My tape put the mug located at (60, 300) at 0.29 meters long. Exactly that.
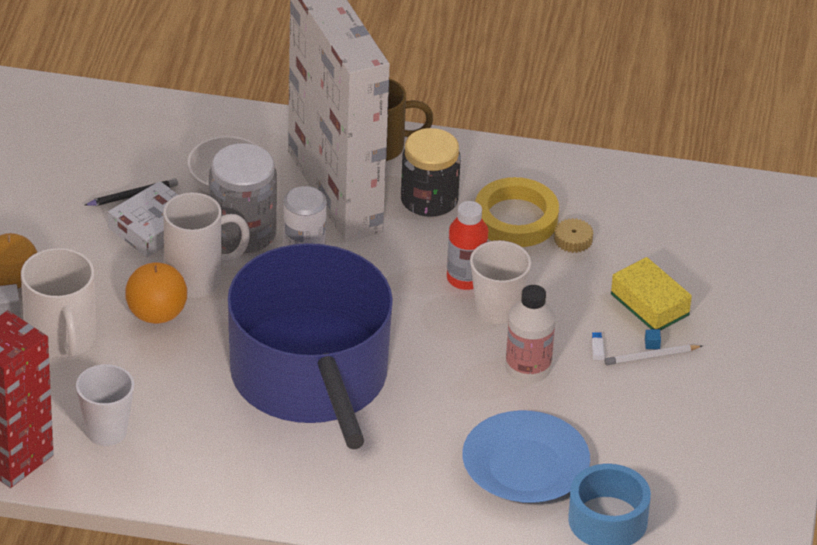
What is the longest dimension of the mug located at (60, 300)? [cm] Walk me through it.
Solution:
Real size = 29.0 cm, as given
No estimate is needed, so the answer is 29.0 cm.
